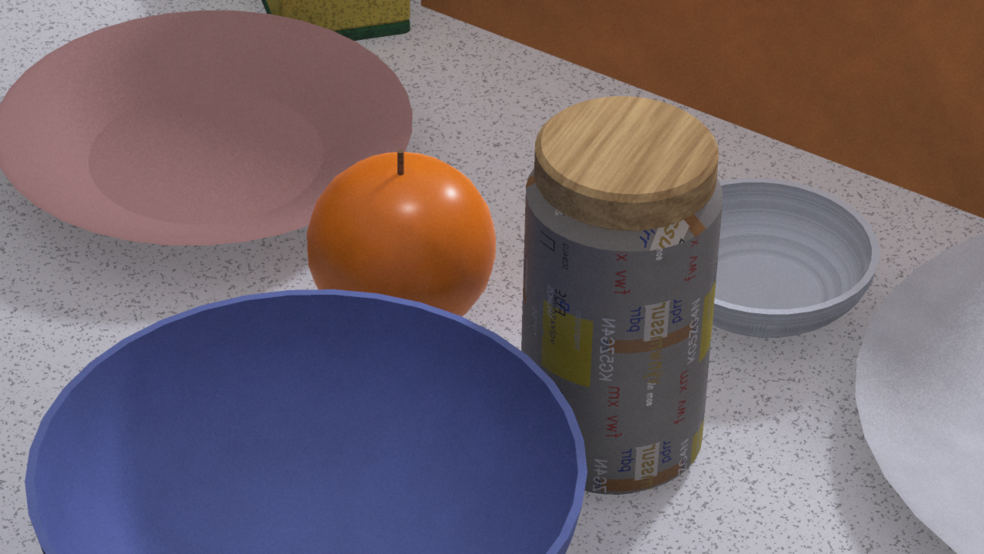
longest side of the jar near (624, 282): 14.2 cm
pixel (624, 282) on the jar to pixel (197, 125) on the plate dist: 30.2 cm
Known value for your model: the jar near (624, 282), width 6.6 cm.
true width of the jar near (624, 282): 6.6 cm
